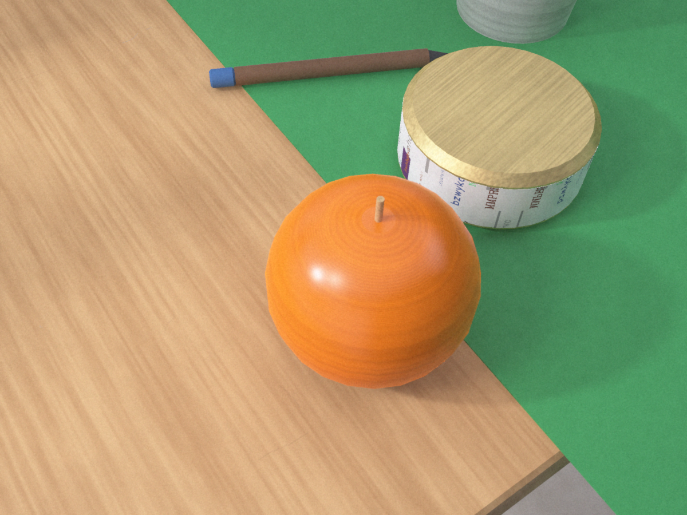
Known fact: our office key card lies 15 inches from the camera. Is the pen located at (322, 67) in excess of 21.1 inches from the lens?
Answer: nope
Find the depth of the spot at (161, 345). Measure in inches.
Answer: 11.6 inches
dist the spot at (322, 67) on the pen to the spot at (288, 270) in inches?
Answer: 6.4 inches
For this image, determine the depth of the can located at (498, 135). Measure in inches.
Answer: 12.4 inches
